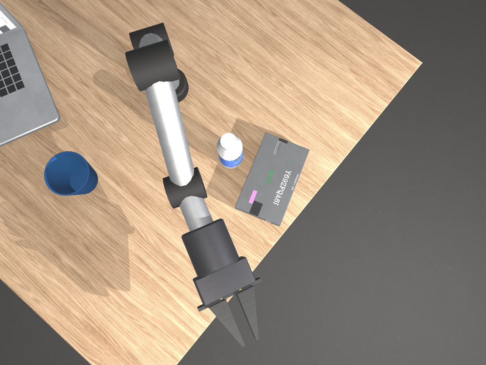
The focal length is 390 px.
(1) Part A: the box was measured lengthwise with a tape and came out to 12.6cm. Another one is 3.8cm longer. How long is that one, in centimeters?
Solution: 16.4cm
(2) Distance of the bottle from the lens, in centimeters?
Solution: about 52.7cm
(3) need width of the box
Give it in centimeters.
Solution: about 7.3cm
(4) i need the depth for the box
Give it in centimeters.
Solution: about 58.2cm
